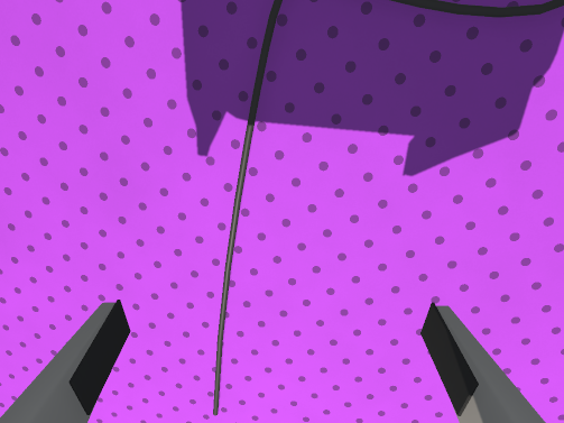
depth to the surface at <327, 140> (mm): 156
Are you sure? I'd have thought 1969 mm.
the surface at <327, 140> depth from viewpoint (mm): 156
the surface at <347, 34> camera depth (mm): 142
